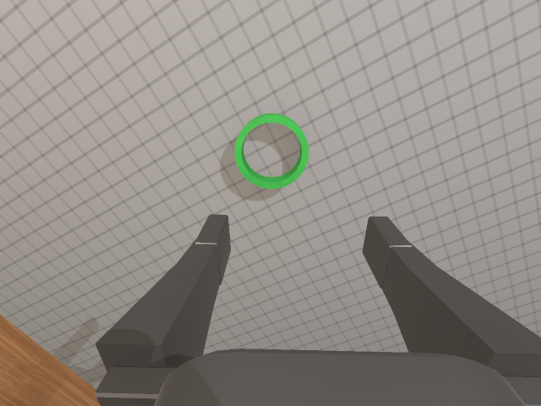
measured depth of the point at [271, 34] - 290 millimetres
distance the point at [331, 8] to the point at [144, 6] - 205 millimetres
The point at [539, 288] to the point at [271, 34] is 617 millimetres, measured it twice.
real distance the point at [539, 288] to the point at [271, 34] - 617 millimetres
